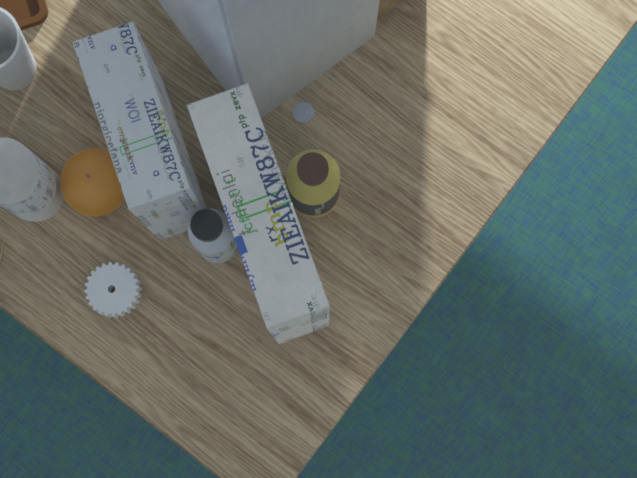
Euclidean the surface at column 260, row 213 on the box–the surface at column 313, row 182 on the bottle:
15 cm
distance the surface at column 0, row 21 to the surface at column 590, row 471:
113 cm
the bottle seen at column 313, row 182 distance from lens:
118 cm
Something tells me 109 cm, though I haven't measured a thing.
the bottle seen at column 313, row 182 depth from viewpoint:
118 cm
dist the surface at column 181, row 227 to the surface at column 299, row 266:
28 cm
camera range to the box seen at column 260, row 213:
104 cm
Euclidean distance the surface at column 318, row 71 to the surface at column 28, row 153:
32 cm
